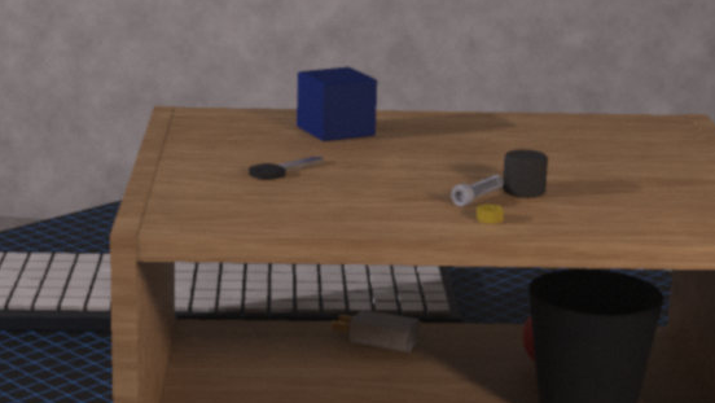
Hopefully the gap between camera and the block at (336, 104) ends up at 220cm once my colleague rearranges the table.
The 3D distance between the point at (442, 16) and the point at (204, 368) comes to 262cm.
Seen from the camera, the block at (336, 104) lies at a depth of 100cm.
